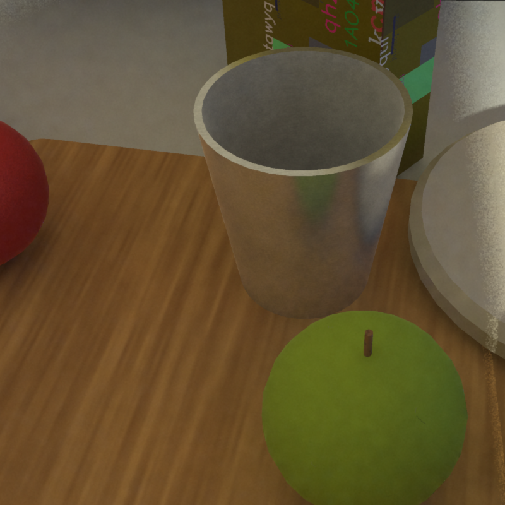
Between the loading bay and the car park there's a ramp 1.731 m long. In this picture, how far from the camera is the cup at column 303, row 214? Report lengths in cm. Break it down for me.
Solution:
Actual span ≈ 7.2 cm
Edges: (204, 153), (388, 204)
Span in pixels = √((388 - 204)² + (204 - 153)²) = 191 px
Focal length ≈ 850 px
Distance from the camera = focal length · actual span / span in pixels = 850 · 7.2 / 191 = 32.0 cm
